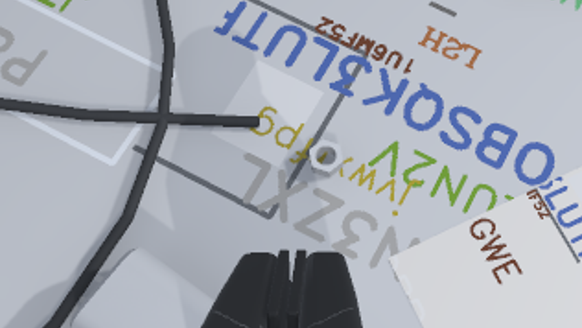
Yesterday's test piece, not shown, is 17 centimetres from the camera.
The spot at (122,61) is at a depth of 37 centimetres.
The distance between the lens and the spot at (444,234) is 33 centimetres.
